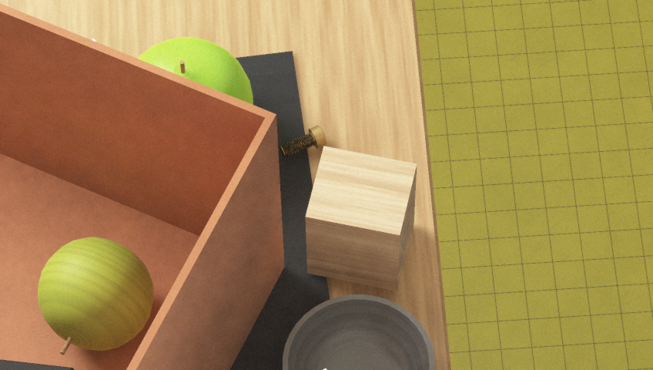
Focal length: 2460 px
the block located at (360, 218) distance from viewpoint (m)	1.3
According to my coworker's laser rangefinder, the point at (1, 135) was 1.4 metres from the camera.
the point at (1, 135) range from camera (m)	1.4
